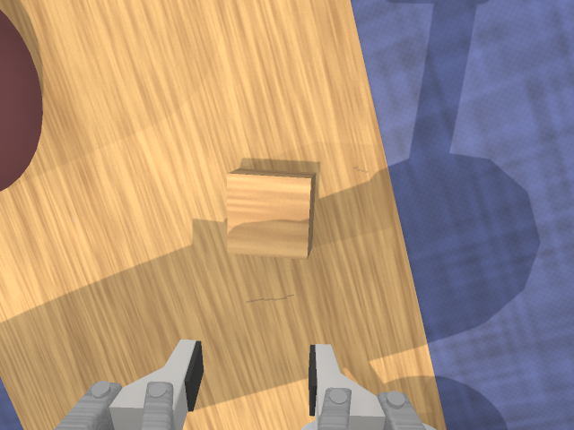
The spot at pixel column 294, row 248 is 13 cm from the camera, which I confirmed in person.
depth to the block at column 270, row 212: 12.9 cm
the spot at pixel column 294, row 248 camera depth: 13 cm
